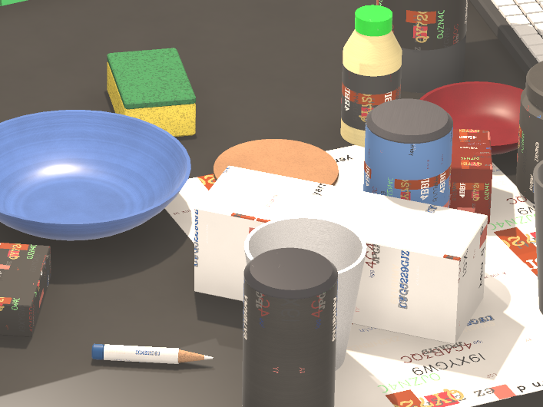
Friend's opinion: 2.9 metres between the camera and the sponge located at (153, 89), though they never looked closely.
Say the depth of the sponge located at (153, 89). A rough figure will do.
3 metres
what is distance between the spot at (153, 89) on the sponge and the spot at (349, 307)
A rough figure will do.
0.4 metres
